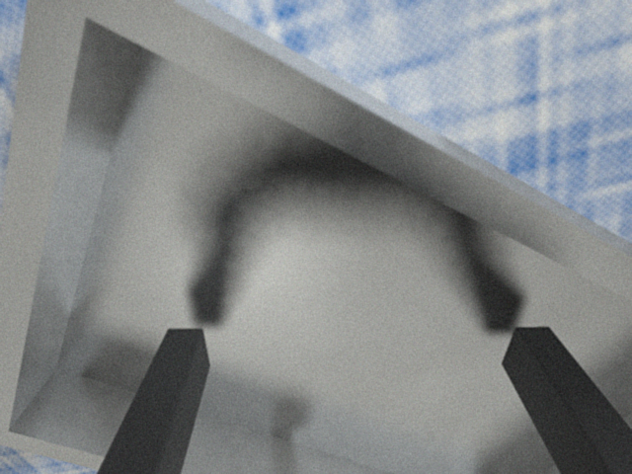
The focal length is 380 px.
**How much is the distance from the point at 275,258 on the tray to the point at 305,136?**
32 millimeters.

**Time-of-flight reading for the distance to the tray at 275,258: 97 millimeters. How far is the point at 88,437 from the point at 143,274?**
51 millimeters.

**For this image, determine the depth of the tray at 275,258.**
97 millimeters.

